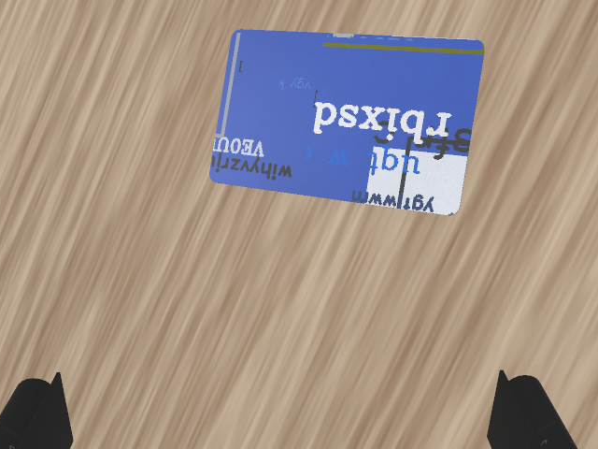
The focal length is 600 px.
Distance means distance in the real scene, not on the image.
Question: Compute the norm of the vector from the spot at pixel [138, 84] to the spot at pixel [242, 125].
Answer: I'd say 47 millimeters.

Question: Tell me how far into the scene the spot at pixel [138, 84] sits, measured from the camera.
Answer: Maybe 224 millimeters.

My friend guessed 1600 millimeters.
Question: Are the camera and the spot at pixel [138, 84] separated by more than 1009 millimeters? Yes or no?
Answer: No.

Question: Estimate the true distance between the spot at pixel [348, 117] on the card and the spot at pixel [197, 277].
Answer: approx 76 millimeters

